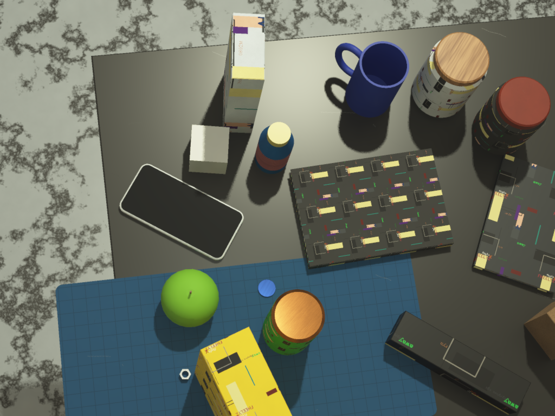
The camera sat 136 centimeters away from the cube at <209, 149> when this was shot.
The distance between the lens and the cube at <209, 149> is 136 centimeters.
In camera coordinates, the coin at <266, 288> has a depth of 137 centimeters.
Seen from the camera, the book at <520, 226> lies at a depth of 142 centimeters.
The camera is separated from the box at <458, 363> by 133 centimeters.
